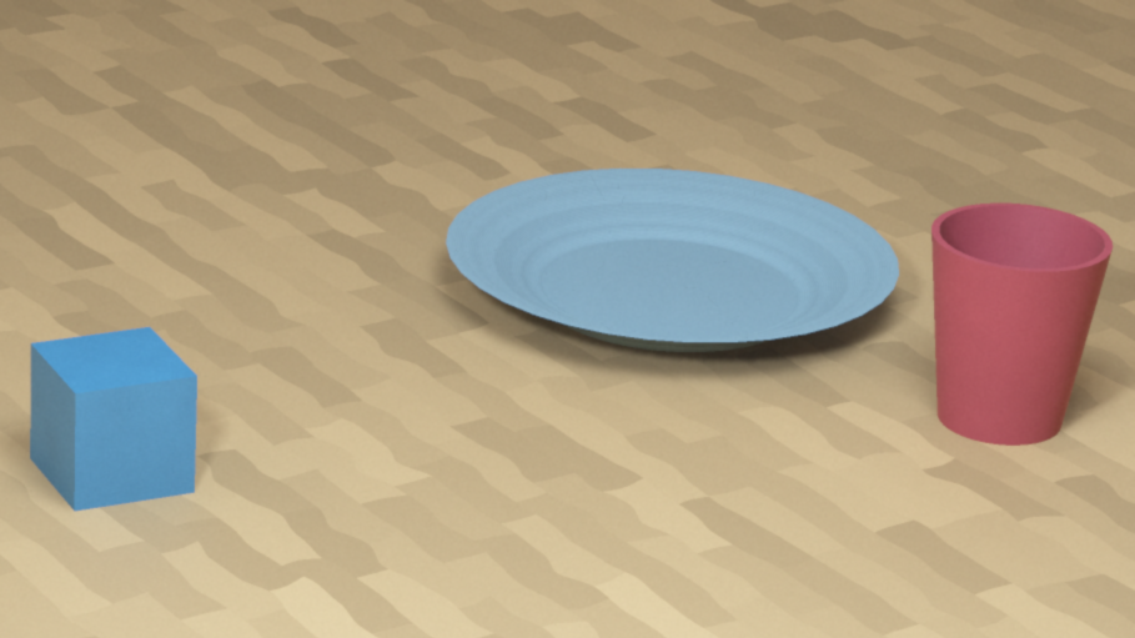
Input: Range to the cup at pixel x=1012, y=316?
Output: I'd estimate 4.9 ft.
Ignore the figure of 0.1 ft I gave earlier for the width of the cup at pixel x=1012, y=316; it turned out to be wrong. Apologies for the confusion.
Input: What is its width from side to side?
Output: I'd put it at 0.2 ft.
